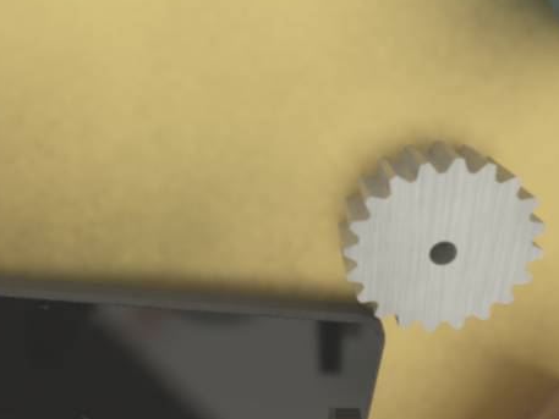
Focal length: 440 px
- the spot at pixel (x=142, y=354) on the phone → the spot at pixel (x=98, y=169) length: 0.059 meters.
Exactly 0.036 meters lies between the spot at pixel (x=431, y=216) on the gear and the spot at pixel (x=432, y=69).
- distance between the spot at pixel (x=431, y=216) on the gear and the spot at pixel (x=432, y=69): 0.036 meters.
